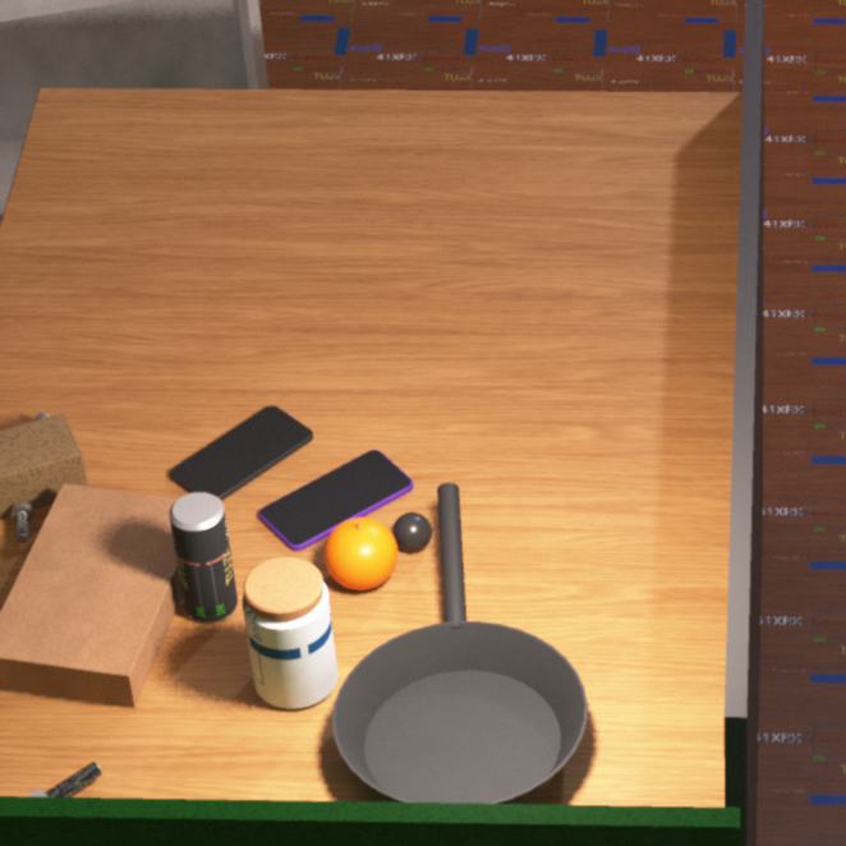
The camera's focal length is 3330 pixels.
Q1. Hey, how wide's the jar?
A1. 0.08 m

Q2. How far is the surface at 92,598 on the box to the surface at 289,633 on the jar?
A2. 0.24 m

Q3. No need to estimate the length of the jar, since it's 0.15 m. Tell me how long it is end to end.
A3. 0.15 m

